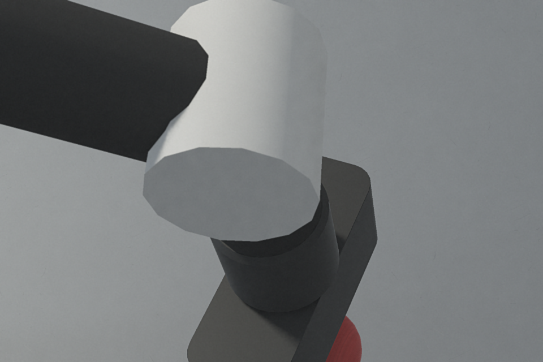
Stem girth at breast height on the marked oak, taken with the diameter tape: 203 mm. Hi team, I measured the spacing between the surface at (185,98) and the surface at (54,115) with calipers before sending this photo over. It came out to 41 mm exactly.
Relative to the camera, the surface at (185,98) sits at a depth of 282 mm.
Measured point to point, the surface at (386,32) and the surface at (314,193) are 473 mm apart.
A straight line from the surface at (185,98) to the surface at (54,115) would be 41 mm long.
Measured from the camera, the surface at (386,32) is 736 mm away.
